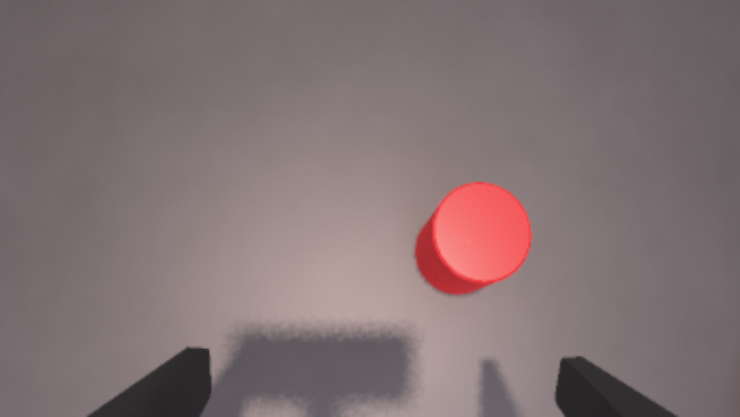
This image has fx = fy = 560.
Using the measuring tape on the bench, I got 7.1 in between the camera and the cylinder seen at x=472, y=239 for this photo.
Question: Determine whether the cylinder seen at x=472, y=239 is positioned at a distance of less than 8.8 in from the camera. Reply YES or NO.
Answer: YES.

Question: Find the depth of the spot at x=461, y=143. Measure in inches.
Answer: 9.3

